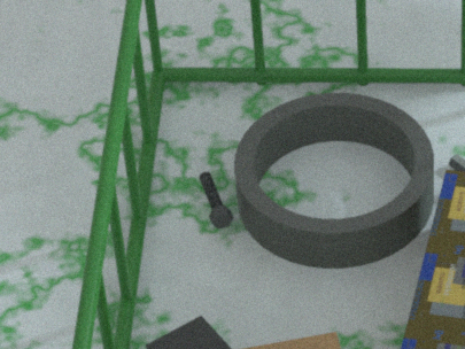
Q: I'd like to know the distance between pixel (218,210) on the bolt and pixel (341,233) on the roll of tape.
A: 6.7 cm
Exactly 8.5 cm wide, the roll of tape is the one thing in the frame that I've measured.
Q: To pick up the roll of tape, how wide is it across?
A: 8.5 cm
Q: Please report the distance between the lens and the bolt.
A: 99.1 cm
